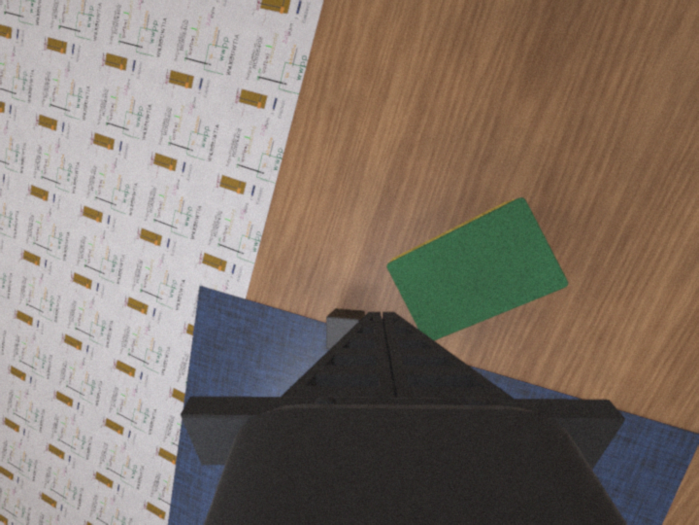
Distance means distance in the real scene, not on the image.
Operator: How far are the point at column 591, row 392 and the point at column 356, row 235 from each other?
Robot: 22.6 centimetres
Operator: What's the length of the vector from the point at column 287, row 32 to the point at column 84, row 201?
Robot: 97.4 centimetres
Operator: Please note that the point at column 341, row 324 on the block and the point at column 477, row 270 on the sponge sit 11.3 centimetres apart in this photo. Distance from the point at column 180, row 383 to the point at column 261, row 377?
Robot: 106 centimetres
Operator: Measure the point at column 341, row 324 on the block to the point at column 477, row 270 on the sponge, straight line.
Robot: 11.3 centimetres
